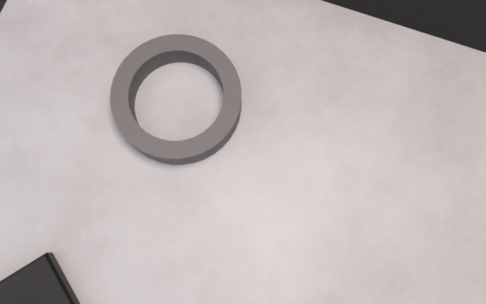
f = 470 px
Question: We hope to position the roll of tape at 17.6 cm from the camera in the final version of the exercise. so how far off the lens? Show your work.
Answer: Physical size ≈ 10.4 cm
Edges: (110, 99), (241, 99)
Size in the image = 241 - 110 = 131 px
Distance from the camera = focal length · physical size / size in the image = 470 · 10.4 / 131 = 37.3 cm
